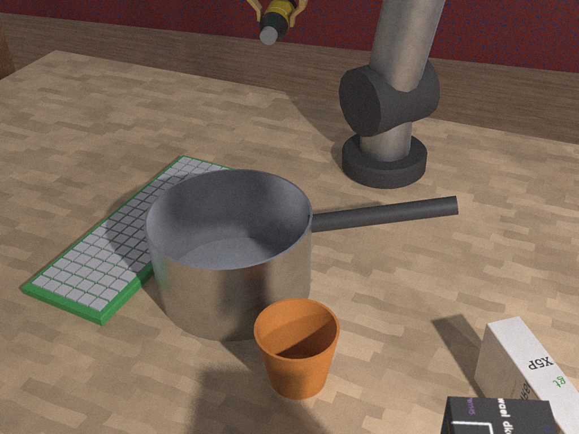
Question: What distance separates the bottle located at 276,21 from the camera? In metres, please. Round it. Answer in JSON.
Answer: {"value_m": 1.16}

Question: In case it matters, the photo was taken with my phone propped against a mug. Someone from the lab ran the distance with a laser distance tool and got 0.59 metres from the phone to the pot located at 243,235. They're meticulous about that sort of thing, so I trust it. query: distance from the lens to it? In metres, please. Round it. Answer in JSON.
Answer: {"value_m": 0.59}

